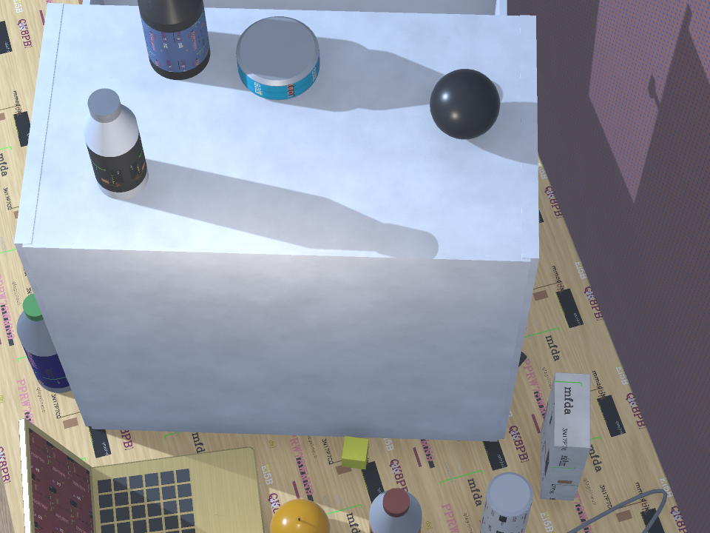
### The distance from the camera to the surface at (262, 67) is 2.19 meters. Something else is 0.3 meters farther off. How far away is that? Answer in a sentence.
It works out to 2.49 meters.

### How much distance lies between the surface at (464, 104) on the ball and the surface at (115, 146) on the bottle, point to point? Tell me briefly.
0.42 meters

